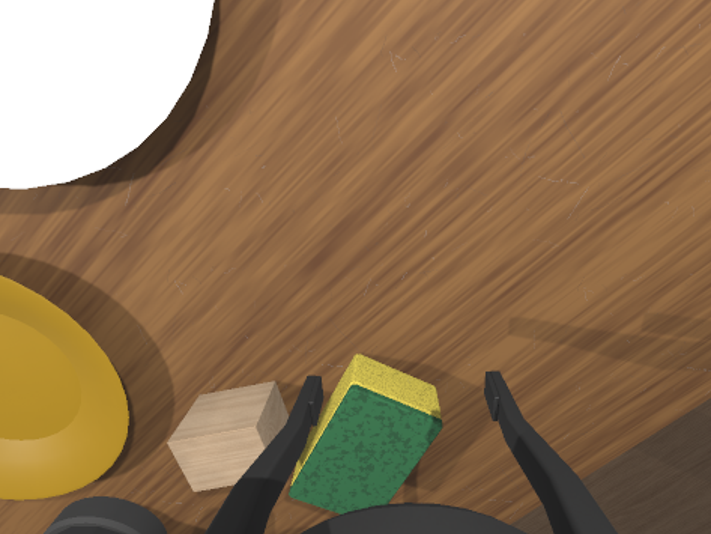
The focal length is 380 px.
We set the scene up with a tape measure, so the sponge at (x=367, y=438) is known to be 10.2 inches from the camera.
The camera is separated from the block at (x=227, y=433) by 10.2 inches.
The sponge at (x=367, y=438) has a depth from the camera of 10.2 inches.
